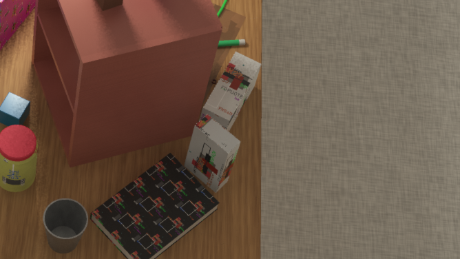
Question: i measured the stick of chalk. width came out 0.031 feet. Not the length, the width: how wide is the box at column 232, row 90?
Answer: That'd be about 0.2 feet.

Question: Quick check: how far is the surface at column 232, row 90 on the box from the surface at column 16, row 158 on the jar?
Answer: Approximately 1.6 feet.

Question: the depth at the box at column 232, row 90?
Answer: It's 9.8 feet away.

